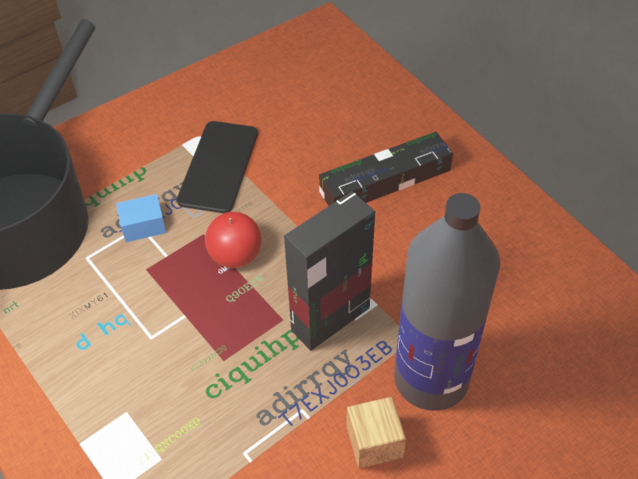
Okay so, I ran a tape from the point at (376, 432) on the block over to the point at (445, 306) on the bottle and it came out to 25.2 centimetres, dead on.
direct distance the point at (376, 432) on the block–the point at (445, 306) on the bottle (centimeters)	25.2
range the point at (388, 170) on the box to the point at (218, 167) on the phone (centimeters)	32.7
